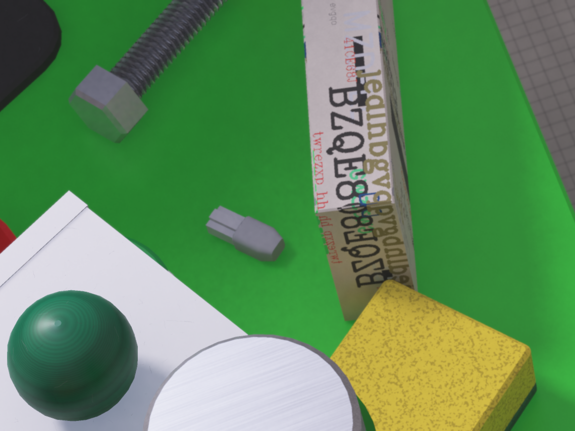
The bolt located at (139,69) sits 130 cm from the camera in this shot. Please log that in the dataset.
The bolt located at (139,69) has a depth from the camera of 130 cm.
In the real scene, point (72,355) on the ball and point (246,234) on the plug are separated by 41.7 cm, point to point.
